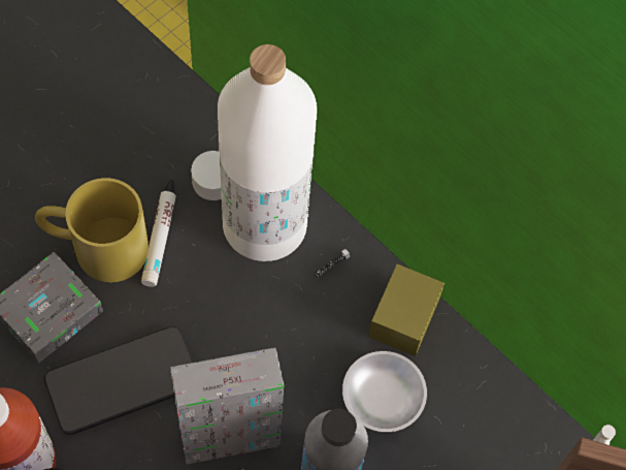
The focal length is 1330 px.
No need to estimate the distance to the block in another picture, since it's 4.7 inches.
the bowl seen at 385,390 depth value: 51.4 inches
